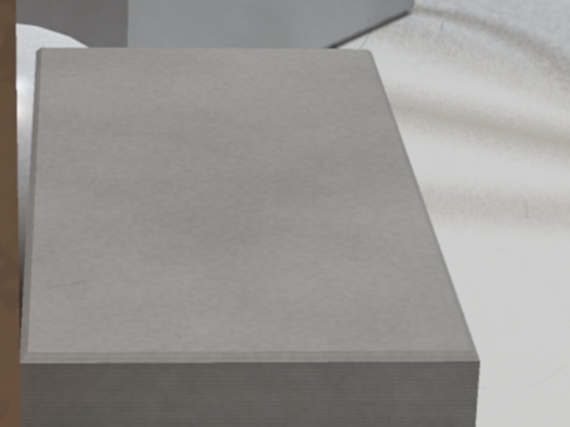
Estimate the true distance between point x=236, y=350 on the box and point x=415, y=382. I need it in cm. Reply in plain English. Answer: Around 1.9 cm, point to point.
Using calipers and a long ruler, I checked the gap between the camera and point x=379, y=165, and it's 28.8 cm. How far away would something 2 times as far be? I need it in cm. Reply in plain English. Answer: That would be 57.6 cm.
